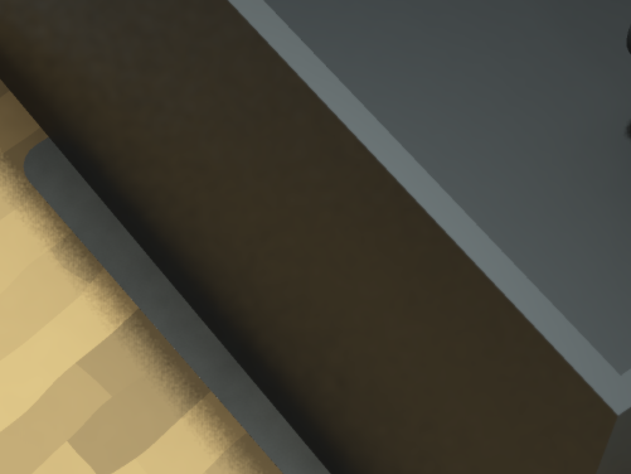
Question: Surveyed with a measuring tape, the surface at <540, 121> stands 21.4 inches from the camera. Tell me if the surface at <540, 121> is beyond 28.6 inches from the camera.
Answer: No

